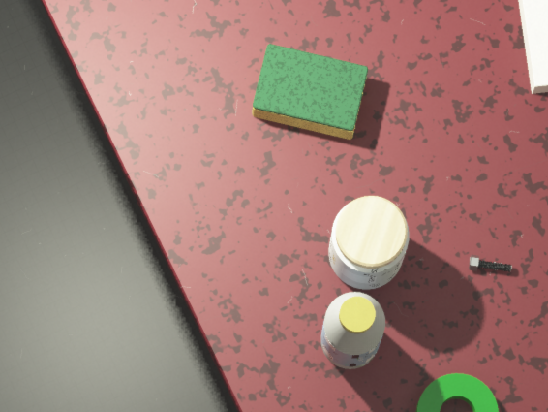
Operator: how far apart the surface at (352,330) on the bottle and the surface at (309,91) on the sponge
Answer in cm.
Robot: 26
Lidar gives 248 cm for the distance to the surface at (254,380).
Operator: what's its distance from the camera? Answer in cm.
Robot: 248
